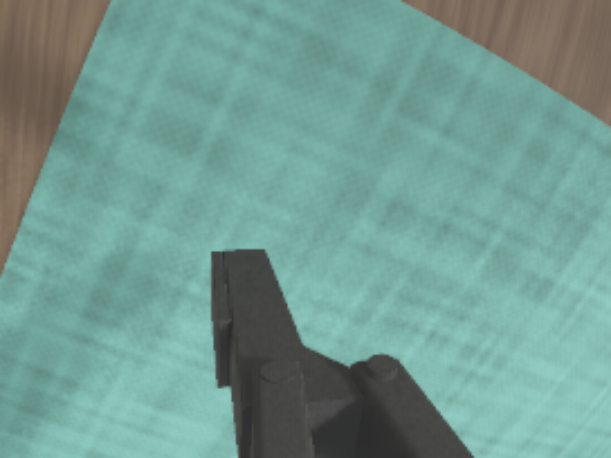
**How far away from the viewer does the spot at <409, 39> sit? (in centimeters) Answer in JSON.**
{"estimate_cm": 14.9}

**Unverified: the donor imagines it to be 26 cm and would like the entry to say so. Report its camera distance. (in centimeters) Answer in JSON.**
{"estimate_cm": 14.9}

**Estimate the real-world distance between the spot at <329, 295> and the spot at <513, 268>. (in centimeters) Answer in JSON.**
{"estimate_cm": 5.6}

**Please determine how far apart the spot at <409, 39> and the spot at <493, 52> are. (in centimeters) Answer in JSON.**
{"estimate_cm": 2.4}

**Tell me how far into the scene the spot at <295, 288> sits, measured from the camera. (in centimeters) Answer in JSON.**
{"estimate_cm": 17.5}

